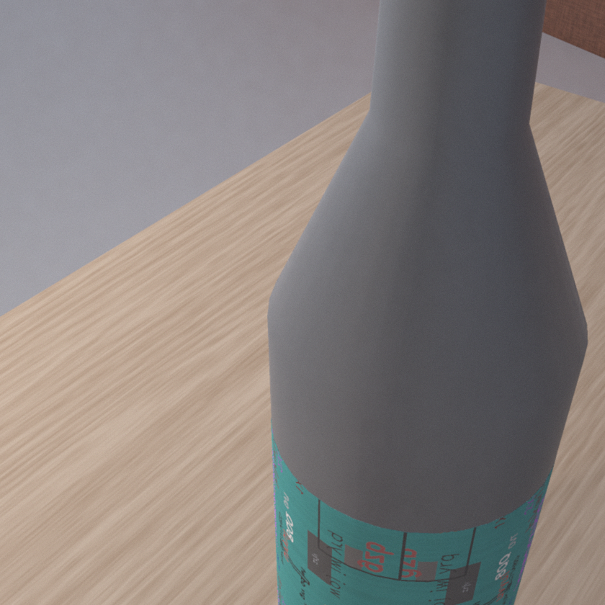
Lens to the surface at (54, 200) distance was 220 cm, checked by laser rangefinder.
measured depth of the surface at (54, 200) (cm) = 220
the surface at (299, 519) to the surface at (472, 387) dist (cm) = 6.6
